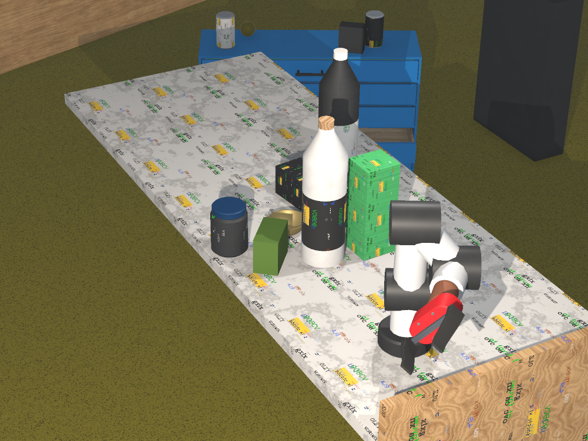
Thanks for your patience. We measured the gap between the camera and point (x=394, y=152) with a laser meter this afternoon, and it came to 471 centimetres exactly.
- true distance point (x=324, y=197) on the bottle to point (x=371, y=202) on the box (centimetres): 10
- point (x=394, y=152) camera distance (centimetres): 471
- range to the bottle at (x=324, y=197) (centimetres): 253
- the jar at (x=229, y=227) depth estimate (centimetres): 260
